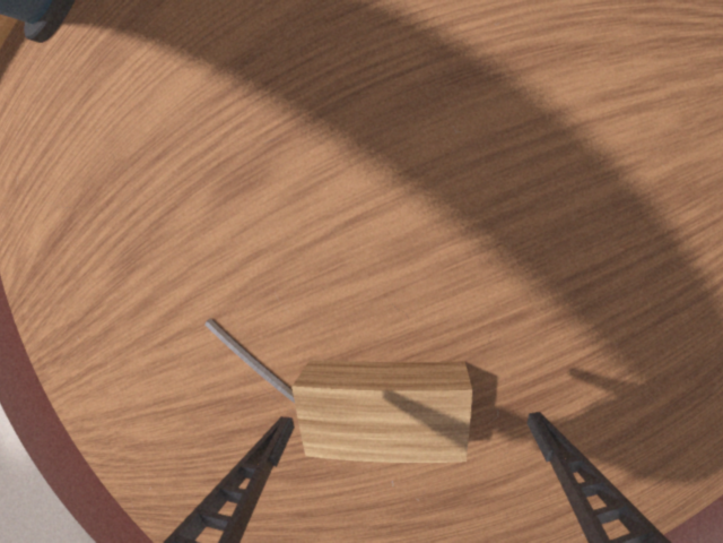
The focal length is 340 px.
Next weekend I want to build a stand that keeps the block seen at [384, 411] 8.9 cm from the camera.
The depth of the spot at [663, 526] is 17.4 cm.
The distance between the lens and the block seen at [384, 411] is 15.2 cm.
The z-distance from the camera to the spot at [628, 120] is 13.1 cm.
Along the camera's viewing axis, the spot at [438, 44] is 14.3 cm out.
